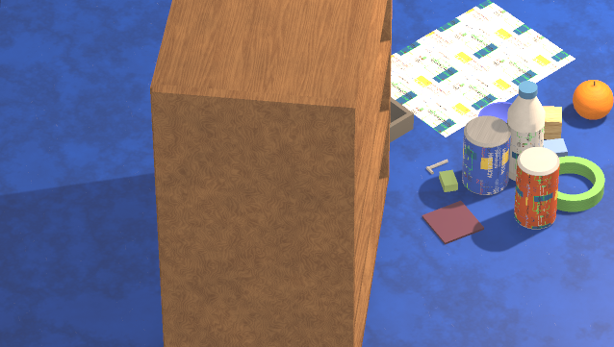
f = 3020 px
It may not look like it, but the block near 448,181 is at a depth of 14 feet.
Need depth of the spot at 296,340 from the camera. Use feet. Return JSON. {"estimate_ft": 12.8}
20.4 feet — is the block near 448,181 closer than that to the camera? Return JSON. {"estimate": true}
